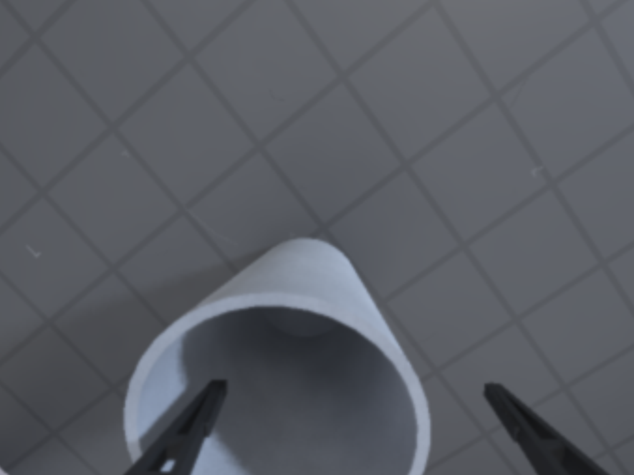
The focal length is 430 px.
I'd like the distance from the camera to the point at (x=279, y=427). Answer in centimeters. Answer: About 14.8 cm
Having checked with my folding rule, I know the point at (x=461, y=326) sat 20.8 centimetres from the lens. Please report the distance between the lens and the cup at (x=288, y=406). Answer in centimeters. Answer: About 15.9 cm
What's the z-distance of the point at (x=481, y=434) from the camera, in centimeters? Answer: About 22 cm
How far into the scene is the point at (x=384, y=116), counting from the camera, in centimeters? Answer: About 19 cm
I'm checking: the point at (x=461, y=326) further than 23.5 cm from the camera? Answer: No
